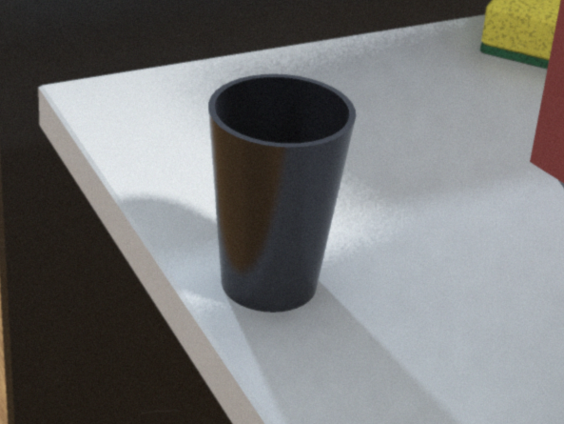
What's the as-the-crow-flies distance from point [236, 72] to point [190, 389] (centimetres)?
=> About 33.2 cm.
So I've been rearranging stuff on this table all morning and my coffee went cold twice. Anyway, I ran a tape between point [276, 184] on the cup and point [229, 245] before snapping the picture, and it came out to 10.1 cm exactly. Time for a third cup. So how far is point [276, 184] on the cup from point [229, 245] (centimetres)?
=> 10.1 cm.
